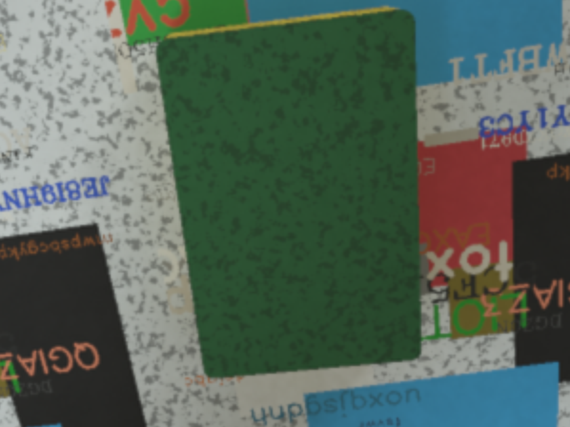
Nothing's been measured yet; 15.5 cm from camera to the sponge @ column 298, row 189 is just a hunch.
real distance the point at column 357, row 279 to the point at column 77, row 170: 9.3 cm.
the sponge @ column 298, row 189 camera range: 18.6 cm.
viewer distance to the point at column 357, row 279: 19.6 cm.
